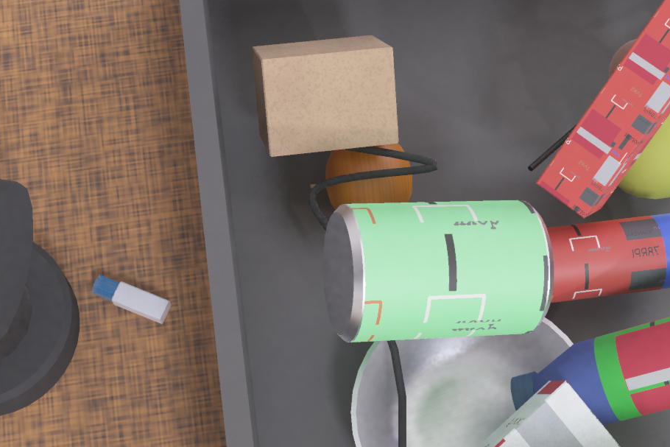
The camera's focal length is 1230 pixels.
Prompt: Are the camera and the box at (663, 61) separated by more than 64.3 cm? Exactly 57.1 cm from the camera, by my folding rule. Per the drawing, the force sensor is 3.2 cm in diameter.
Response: no

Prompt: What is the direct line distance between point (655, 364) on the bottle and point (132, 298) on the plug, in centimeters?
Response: 27.2

